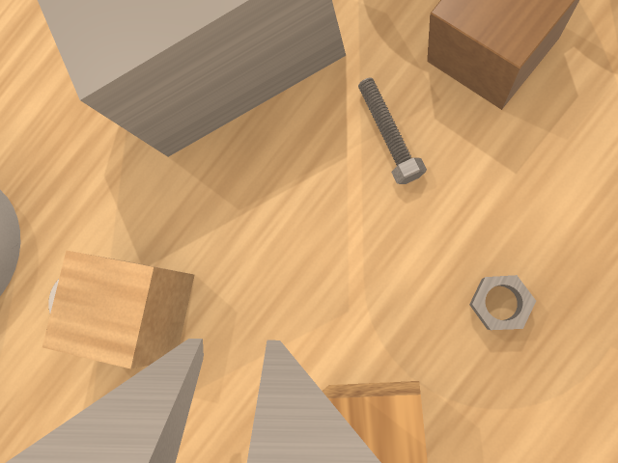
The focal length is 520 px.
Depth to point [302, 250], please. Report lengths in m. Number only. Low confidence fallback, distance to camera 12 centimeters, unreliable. 0.18
